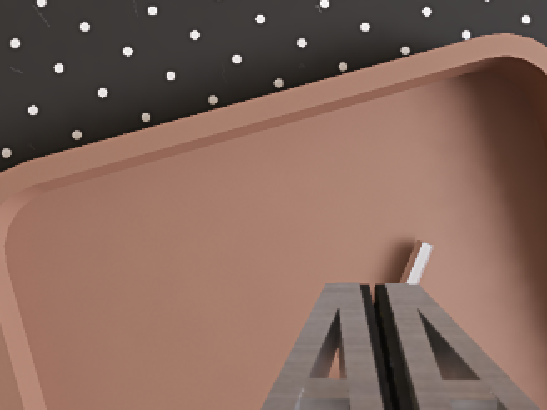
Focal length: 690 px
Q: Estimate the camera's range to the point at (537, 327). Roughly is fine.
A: Approx. 22 centimeters
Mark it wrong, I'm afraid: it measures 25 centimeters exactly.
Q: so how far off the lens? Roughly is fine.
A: 25 centimeters
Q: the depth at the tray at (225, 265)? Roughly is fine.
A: Approx. 24 centimeters
